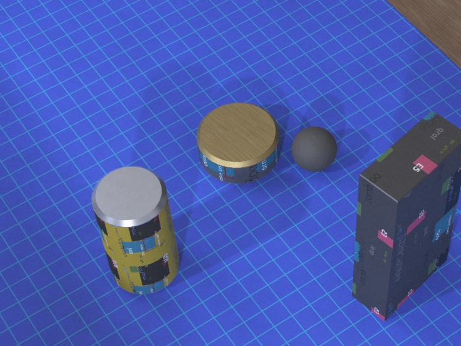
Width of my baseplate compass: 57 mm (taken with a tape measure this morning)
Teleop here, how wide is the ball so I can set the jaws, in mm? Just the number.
44

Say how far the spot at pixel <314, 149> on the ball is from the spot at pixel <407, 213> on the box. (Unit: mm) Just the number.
213

